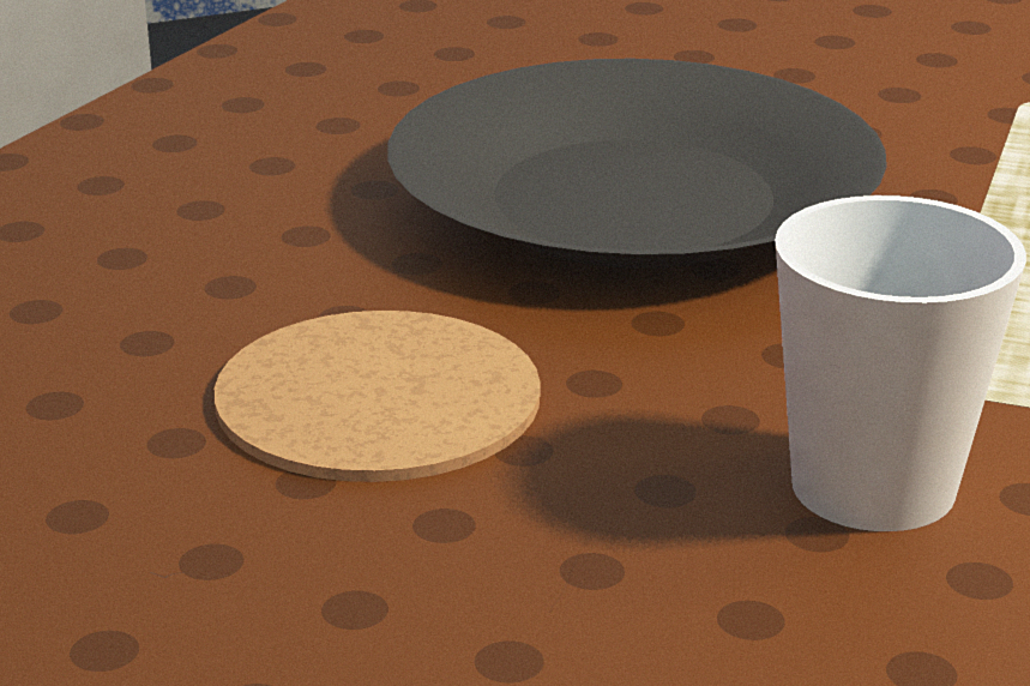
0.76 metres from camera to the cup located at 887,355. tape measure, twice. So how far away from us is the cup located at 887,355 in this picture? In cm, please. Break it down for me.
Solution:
Distance from the camera = 76.0 cm, as given
There's nothing to calculate: the depth is 76.0 cm.
